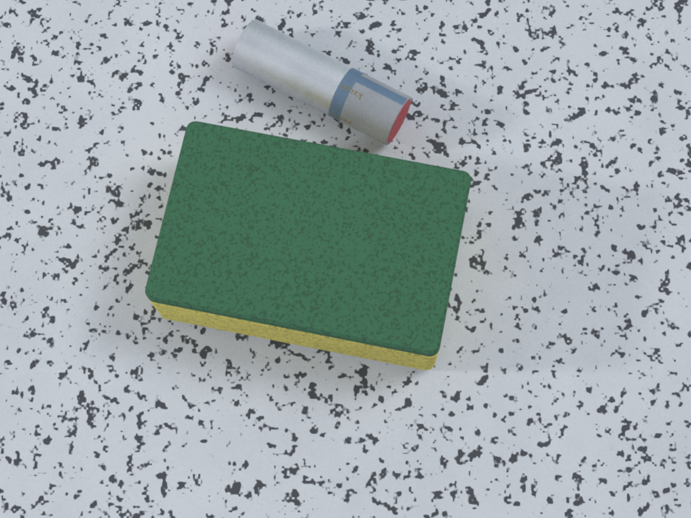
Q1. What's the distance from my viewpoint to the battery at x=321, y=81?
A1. 18.7 inches

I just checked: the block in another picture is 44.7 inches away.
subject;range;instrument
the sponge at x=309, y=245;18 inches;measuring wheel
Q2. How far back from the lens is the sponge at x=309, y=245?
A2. 18 inches

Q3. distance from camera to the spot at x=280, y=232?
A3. 18.1 inches

